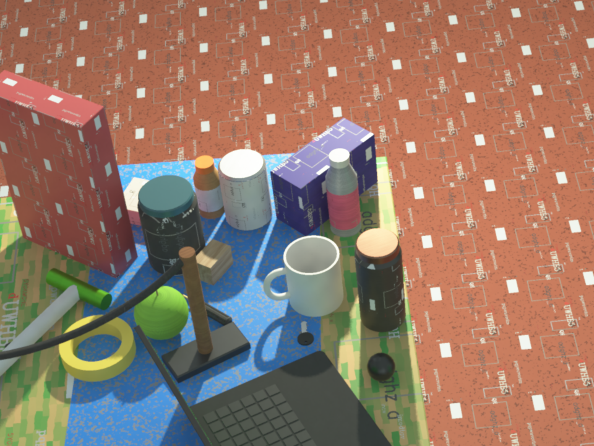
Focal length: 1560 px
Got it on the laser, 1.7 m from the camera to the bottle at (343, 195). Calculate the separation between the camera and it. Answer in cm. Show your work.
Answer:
Distance ~ 170.0 cm (given)
No estimate is needed, so the answer is 170.0 cm.
